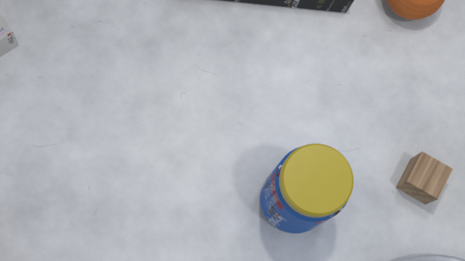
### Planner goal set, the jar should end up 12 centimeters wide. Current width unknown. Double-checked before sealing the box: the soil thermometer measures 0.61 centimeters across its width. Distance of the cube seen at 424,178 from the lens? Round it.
75 centimeters

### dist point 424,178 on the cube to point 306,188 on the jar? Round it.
16 centimeters

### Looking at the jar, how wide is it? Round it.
7 centimeters

